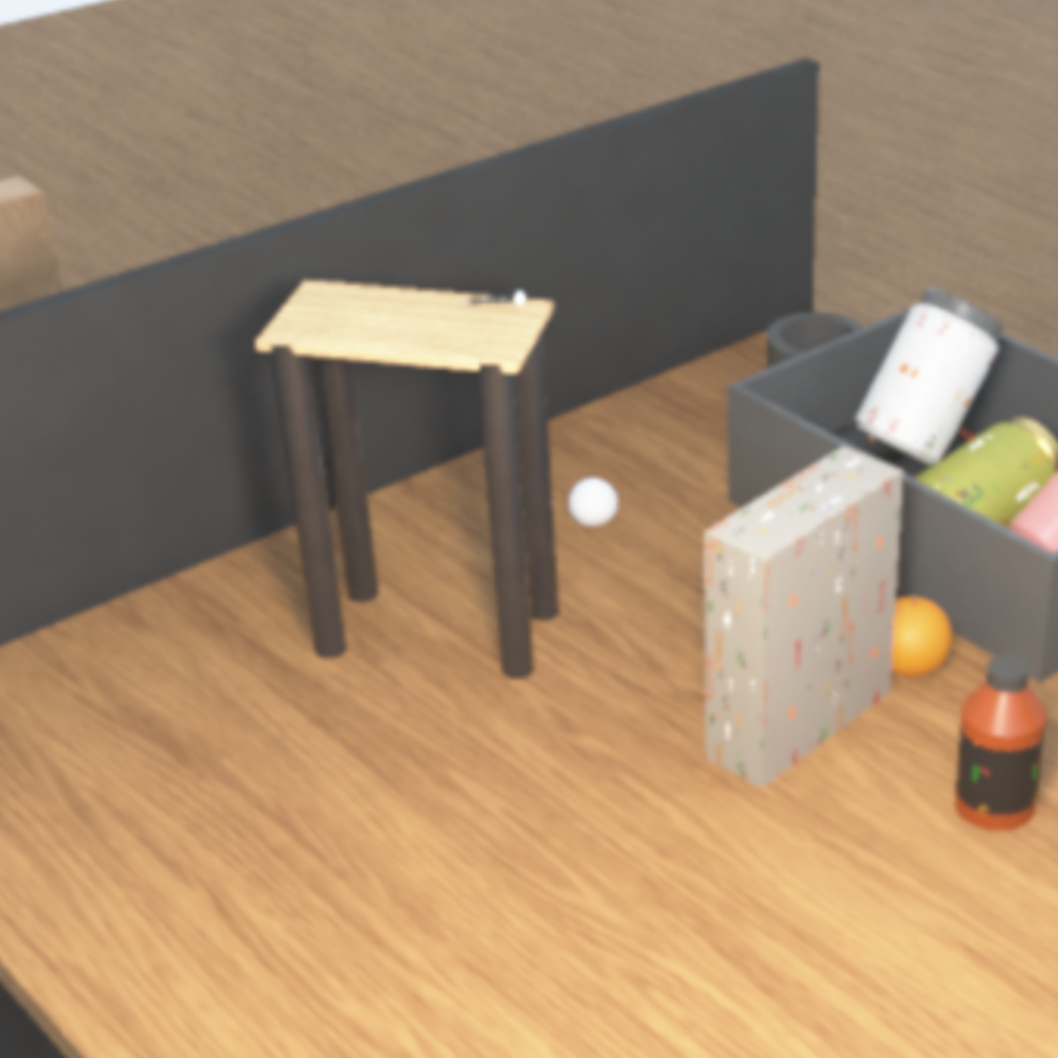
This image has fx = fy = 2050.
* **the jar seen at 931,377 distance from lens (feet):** 5.7
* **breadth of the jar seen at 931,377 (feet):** 0.3
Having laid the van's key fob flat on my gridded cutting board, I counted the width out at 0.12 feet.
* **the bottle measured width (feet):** 0.2
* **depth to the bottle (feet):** 4.8
